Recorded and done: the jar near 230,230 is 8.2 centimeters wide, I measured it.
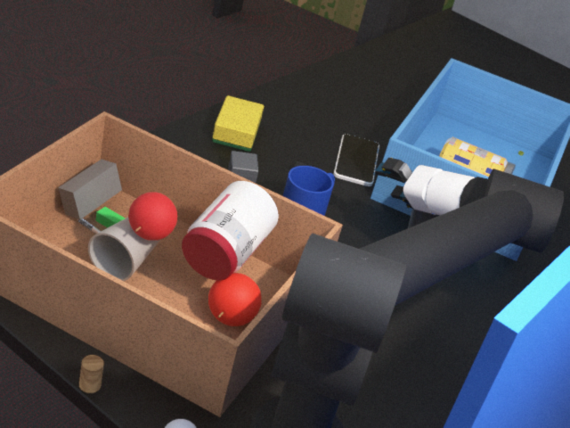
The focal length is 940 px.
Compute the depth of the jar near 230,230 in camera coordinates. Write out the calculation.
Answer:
True span: about 8.2 cm, as given
Opposite edges: (206, 209), (253, 252)
Span in the image = sqrt((253 - 206)^2 + (252 - 209)^2) = 64 px
Depth = focal length * true span / span in the image = 940 * 8.2 / 64 = 120.4 cm
